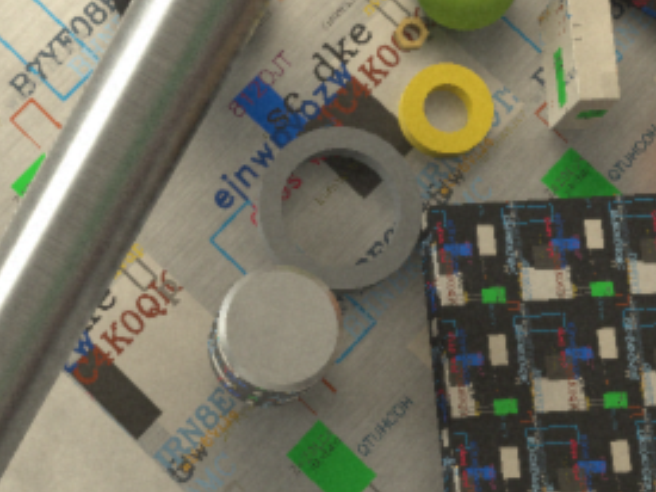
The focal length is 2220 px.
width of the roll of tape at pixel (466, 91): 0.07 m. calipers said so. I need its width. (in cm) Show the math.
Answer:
Actual size = 7.0 cm (given)
So the width is 7.0 cm.
